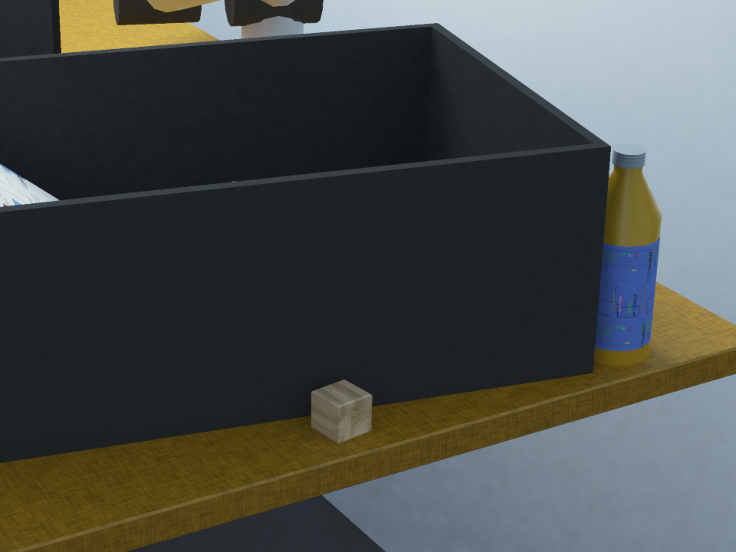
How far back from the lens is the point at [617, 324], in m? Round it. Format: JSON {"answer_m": 1.7}
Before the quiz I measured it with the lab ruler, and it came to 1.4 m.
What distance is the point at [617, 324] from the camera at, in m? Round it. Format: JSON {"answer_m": 1.4}
